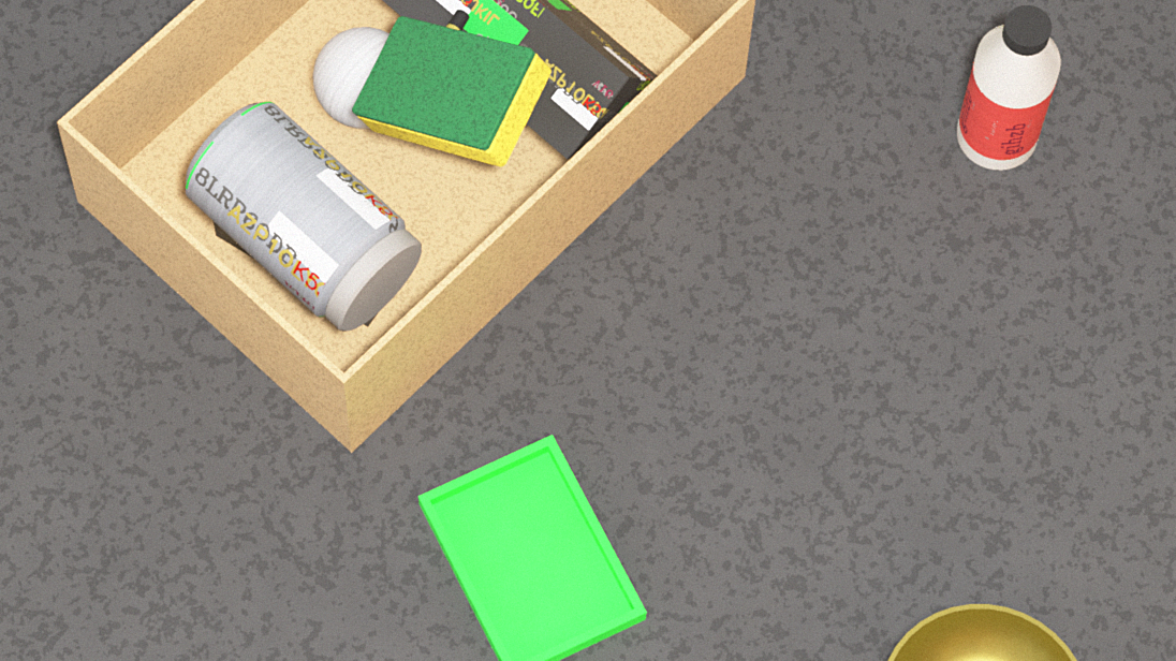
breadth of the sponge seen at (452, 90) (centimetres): 8
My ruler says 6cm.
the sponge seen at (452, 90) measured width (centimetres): 6
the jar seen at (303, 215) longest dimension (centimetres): 12
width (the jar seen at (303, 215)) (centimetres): 6
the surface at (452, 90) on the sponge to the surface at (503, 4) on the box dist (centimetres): 8
